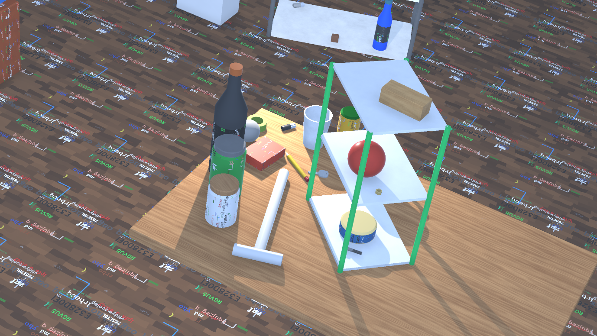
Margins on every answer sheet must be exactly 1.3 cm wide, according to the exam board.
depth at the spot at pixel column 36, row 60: 435 cm.
